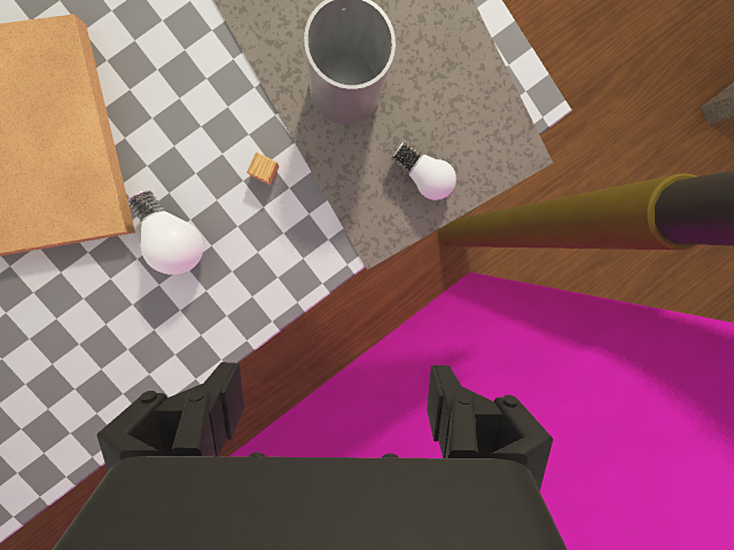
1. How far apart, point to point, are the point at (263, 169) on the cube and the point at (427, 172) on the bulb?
171 mm
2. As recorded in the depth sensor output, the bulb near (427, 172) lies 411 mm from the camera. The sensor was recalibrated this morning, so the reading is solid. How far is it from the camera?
411 mm
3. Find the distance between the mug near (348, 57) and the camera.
426 mm
